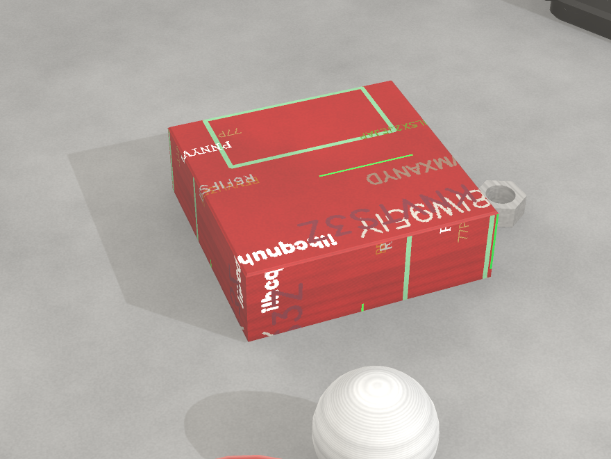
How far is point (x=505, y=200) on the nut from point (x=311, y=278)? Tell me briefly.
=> Roughly 9.6 cm in a straight line.
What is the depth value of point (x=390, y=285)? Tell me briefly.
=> Somewhere near 40 cm.
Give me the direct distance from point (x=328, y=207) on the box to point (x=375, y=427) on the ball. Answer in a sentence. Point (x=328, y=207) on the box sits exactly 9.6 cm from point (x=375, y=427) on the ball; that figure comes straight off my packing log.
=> It's 9.6 cm, as stated.
